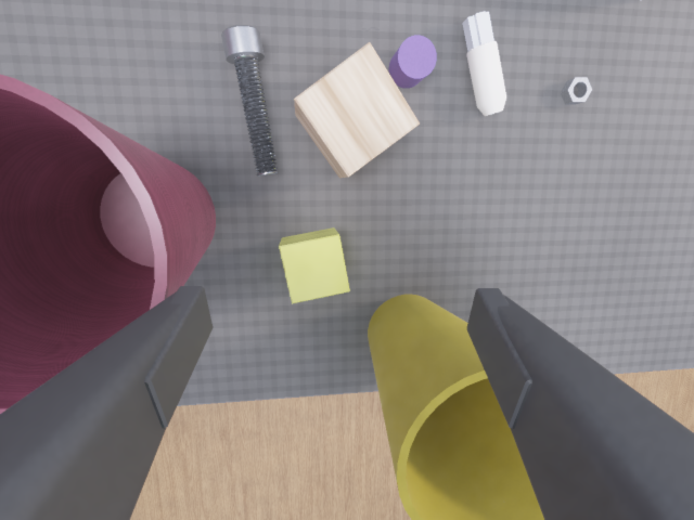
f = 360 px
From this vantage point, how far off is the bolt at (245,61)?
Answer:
176 mm
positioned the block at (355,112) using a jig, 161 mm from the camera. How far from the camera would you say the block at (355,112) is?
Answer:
161 mm
